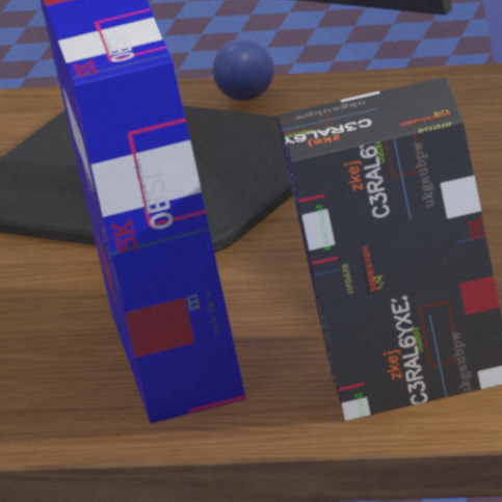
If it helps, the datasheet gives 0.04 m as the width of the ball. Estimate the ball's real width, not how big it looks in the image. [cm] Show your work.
Physical size = 4.0 cm (as stated)
So the width is 4.0 cm.
